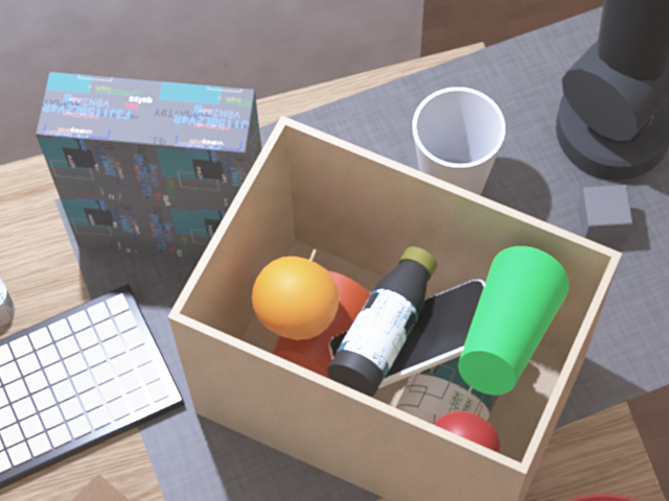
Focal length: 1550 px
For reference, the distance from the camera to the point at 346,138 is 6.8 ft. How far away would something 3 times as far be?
20.4 ft

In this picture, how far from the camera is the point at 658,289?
around 6.5 ft

